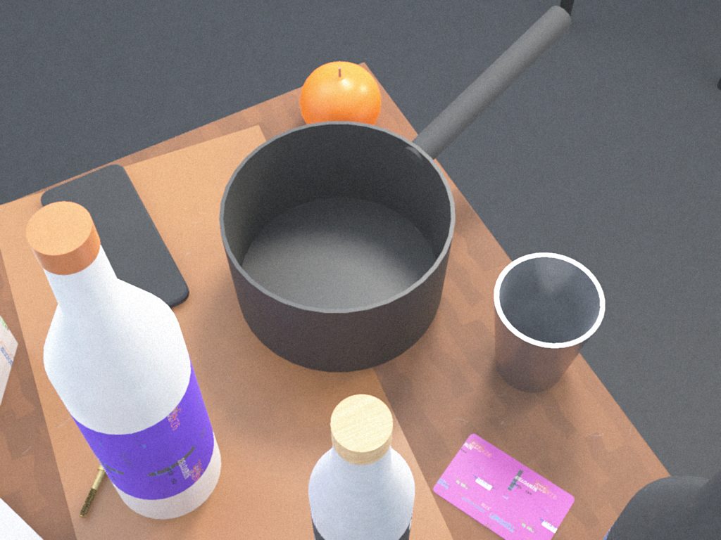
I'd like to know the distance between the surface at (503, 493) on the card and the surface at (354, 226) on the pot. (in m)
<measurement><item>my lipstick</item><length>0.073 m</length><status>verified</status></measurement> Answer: The distance is about 0.25 m.
